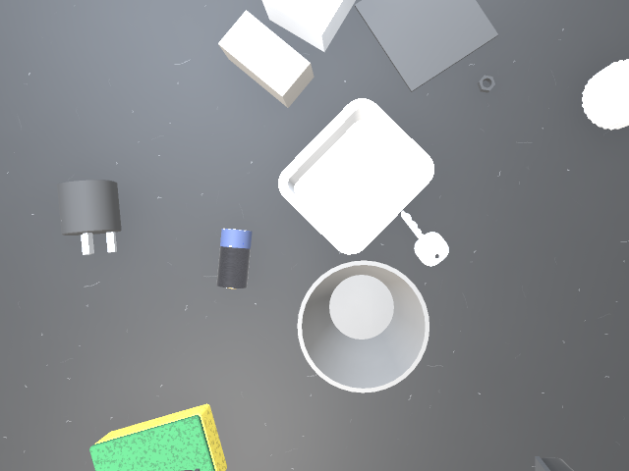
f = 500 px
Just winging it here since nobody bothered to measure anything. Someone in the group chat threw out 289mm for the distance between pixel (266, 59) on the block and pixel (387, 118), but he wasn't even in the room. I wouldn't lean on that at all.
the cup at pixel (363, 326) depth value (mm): 442
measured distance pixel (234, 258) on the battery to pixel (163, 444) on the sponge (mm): 163
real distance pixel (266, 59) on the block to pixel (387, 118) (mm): 112
